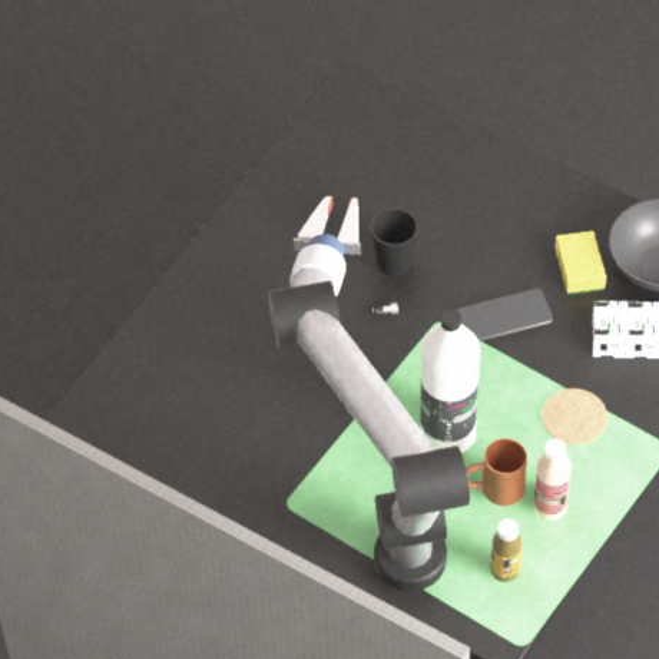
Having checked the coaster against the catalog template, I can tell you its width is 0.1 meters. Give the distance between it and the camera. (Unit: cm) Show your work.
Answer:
Real size = 10.0 cm (as stated)
Endpoints: (542, 416), (606, 416)
Size in the image = 606 − 542 = 64 px
Focal length ≈ 2520 px
Distance = focal length × real size ÷ size in the image = 2520 × 10.0 ÷ 64 = 393.8 cm
